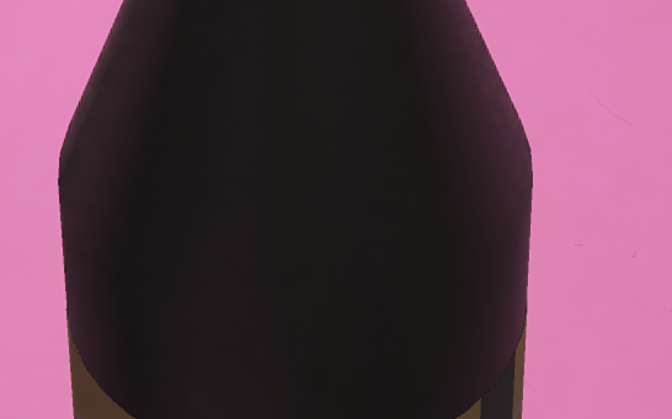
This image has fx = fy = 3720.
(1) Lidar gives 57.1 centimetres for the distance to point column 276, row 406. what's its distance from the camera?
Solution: 57.1 centimetres
